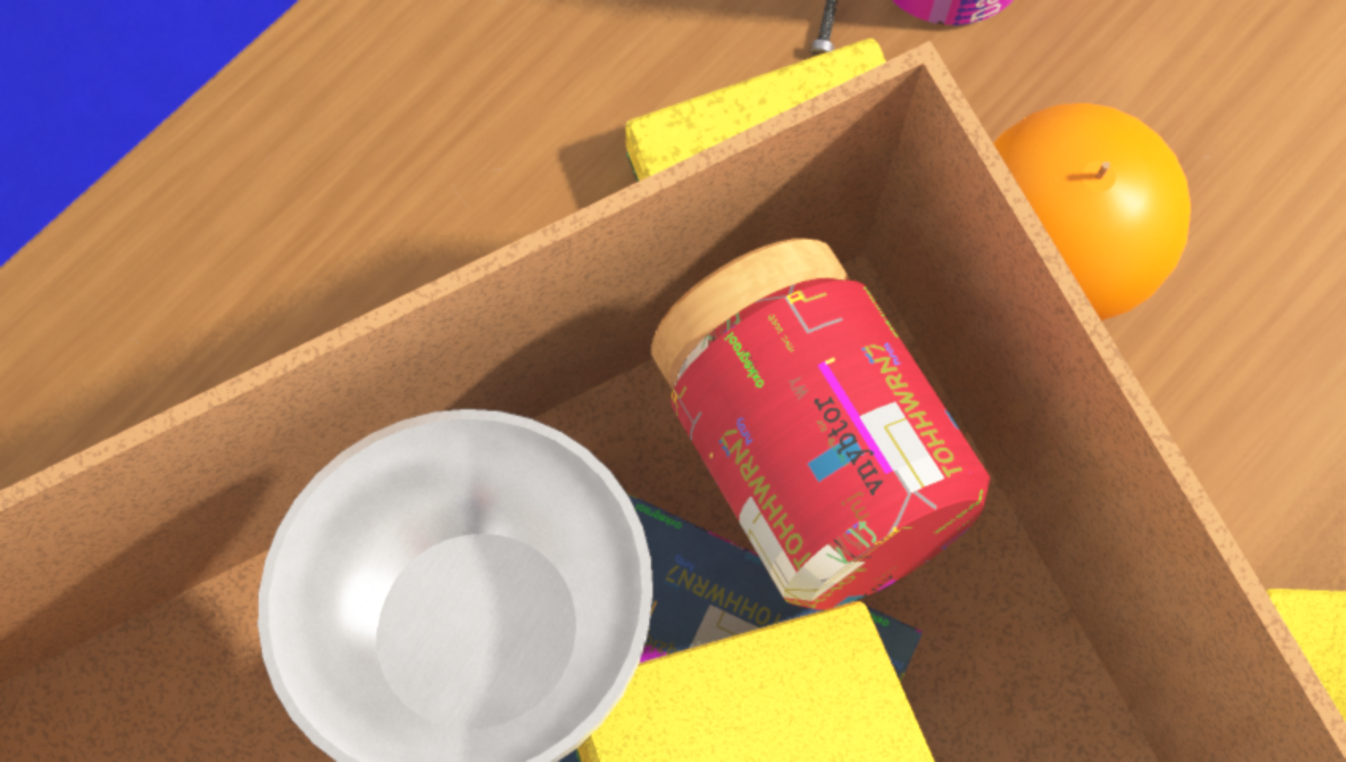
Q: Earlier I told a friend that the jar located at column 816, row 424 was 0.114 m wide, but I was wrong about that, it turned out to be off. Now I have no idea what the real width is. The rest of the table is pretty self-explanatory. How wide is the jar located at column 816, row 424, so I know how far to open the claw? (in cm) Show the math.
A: Depth ≈ 55.6 cm
Edge pixels: (715, 480), (914, 360)
Apparent span = √((914 − 715)² + (480 − 360)²) = 232 px
Focal length ≈ 1870 px
Real span = depth × apparent span / focal length = 55.6 × 232 / 1870 = 6.9 cm
